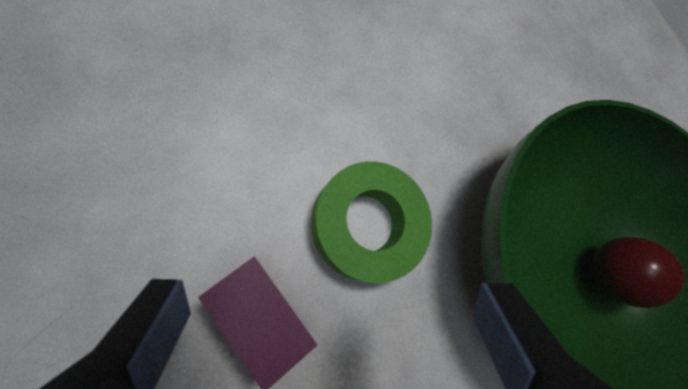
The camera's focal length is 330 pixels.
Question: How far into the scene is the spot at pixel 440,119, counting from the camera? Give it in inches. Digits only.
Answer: 8.7

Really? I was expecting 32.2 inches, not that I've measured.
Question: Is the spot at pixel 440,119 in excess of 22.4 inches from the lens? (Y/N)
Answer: N

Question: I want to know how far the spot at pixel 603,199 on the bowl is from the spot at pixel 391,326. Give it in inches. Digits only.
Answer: 6.6

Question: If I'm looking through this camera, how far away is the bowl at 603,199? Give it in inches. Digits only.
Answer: 8.9

